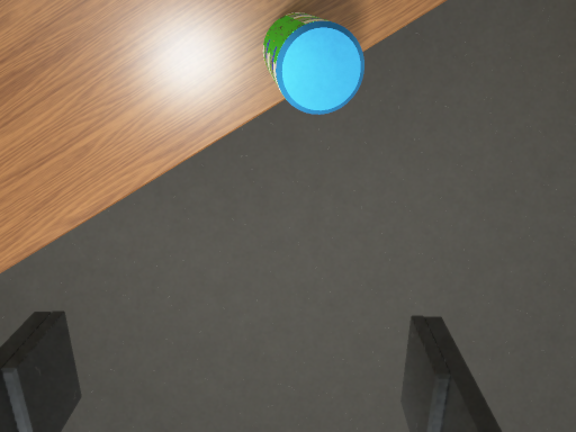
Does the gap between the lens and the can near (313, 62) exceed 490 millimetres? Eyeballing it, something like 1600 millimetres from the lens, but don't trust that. No
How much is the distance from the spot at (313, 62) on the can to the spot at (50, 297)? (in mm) approx 1227 millimetres
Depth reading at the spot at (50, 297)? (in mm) I'd say 1283 millimetres.
